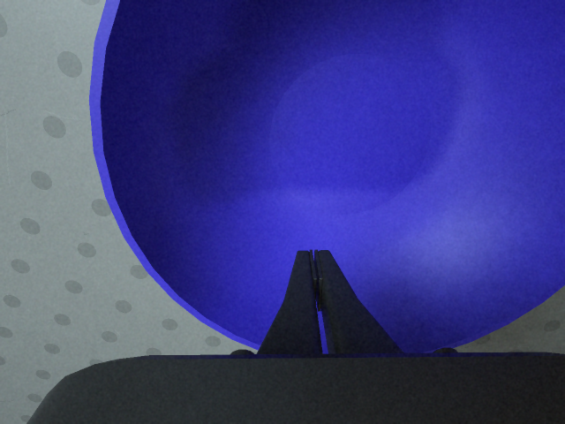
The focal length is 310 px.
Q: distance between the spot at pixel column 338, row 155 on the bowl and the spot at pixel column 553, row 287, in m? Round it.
0.1 metres
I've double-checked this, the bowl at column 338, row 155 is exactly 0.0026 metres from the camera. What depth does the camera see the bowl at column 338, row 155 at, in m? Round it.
That 0.0026 metres doesn't fit this picture. I'd estimate 0.14 metres.
